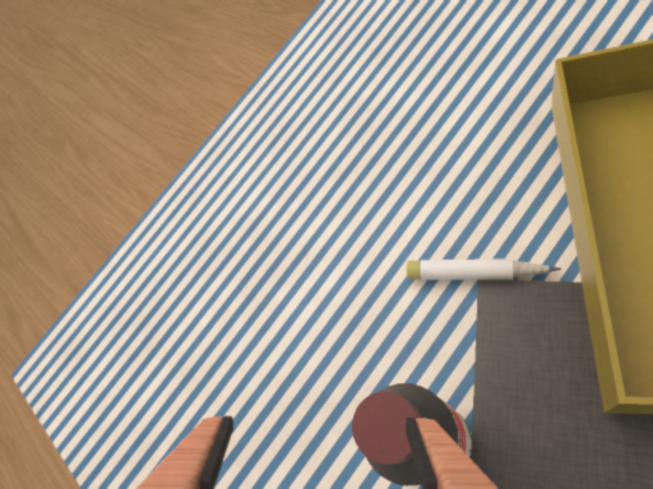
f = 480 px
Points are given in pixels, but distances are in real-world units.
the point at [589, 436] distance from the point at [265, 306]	265 mm.
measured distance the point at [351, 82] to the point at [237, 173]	155 mm.
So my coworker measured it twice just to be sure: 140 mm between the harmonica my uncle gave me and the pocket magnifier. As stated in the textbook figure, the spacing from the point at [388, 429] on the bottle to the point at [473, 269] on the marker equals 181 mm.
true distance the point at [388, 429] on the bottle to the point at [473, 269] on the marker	181 mm.
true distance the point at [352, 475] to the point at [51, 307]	1580 mm.
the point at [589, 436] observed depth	300 mm.
